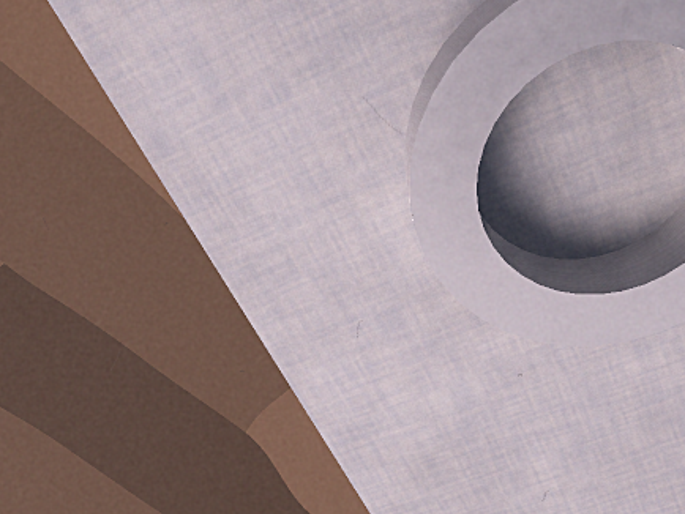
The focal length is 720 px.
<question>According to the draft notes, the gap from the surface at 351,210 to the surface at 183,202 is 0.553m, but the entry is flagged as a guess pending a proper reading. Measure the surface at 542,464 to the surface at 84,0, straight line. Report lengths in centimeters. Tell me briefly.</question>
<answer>Straight line: 23.1 cm.</answer>
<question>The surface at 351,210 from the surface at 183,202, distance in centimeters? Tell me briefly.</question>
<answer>approx 5.4 cm</answer>
